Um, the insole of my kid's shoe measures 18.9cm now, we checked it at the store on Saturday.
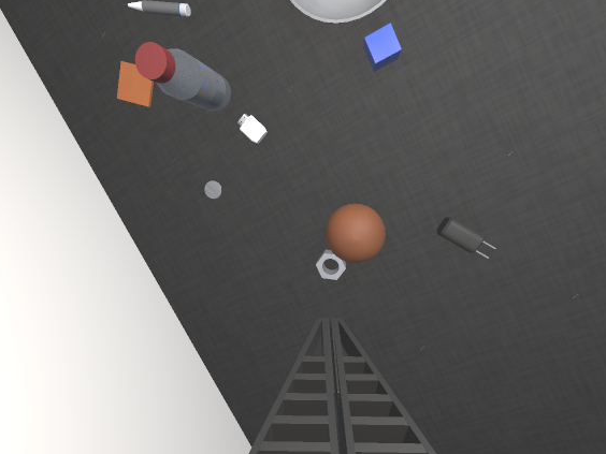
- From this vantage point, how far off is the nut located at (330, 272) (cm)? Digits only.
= 37.7
